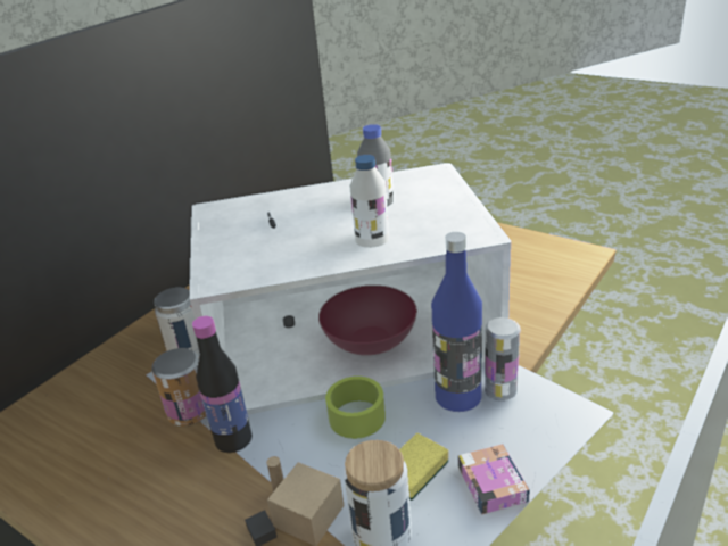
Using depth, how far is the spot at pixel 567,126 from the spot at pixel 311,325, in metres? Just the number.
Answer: 3.544
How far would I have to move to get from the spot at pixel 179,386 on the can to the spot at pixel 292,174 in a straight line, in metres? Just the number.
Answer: 0.771
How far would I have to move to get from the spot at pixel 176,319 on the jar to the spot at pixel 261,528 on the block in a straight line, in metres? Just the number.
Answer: 0.418
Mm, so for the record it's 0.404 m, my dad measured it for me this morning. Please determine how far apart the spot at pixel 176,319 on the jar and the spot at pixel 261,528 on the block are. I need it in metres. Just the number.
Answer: 0.404
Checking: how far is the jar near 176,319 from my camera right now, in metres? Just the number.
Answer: 1.157
